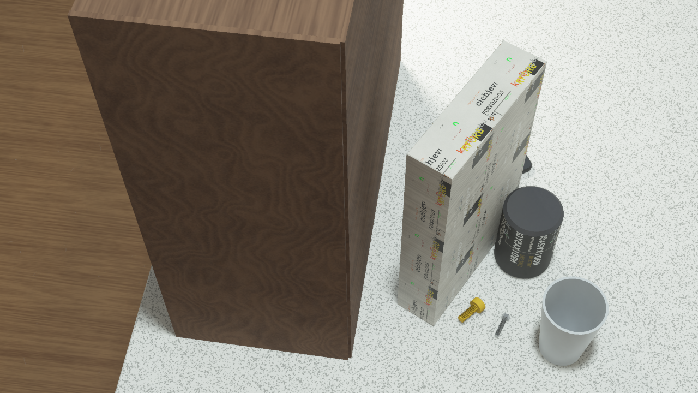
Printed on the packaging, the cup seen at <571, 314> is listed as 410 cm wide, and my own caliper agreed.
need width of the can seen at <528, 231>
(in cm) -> approximately 7.1 cm
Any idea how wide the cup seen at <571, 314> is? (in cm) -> About 7.5 cm, going by the photo. Is 410 cm a typo?
